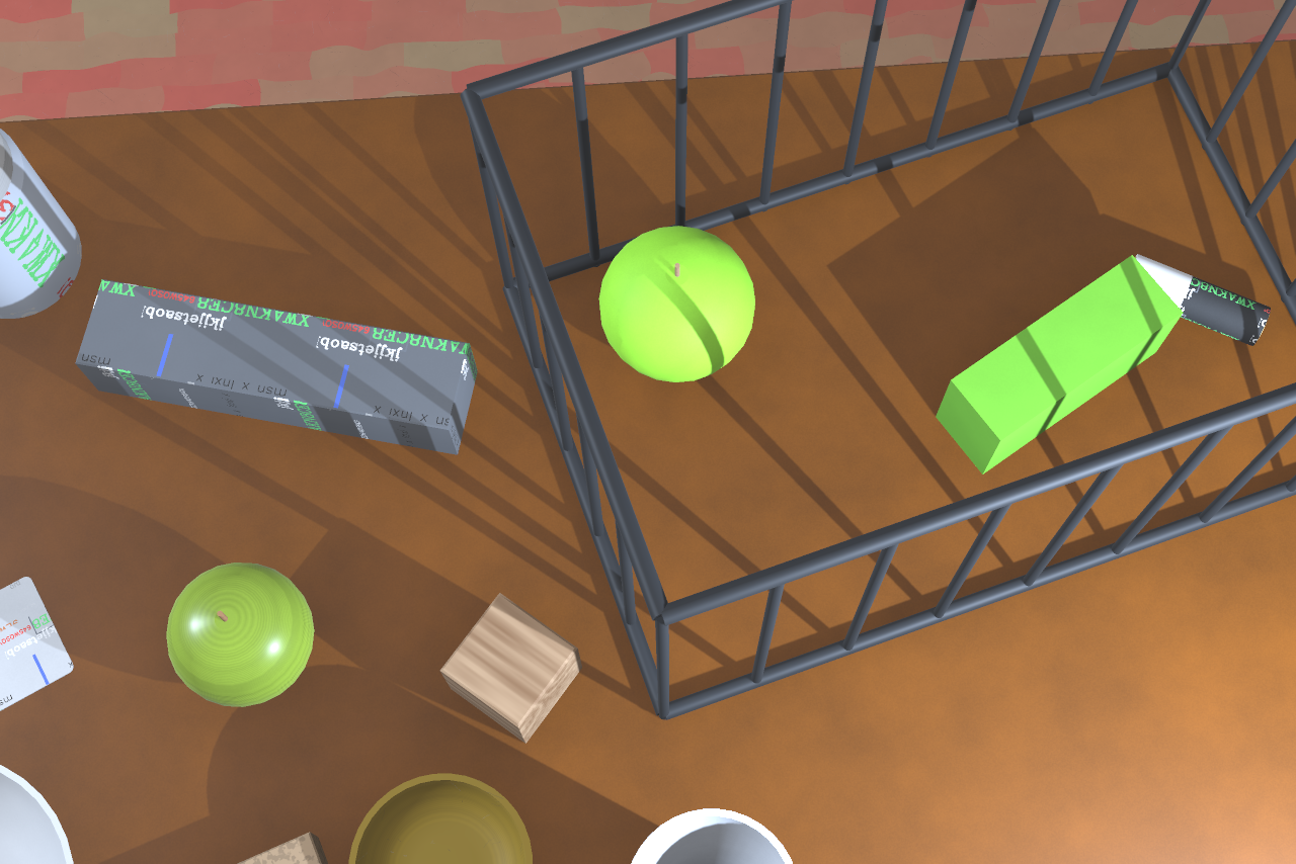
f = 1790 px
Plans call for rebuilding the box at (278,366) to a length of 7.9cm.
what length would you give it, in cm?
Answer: 18.9
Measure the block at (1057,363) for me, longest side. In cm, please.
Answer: 12.1
